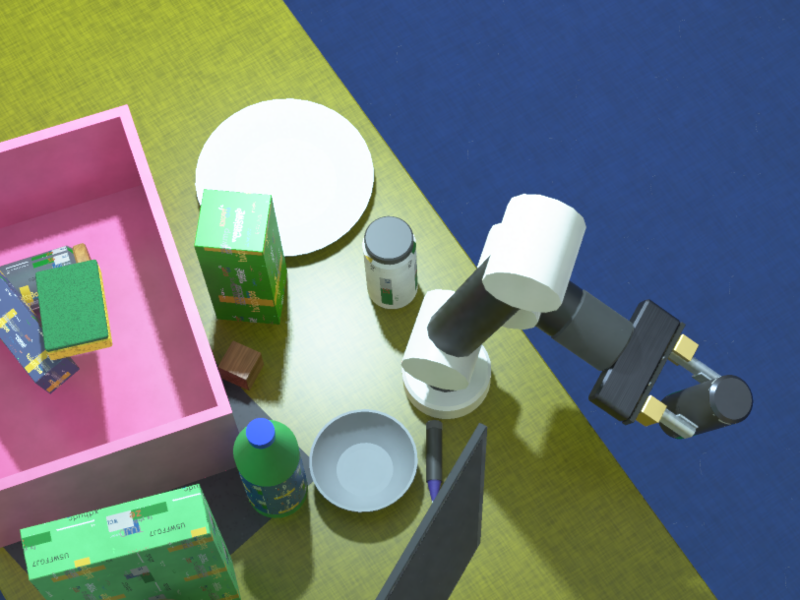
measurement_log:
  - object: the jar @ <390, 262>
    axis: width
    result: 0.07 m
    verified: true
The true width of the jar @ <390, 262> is 0.07 m.
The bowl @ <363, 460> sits 2.39 m from the camera.
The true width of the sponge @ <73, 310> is 0.08 m.
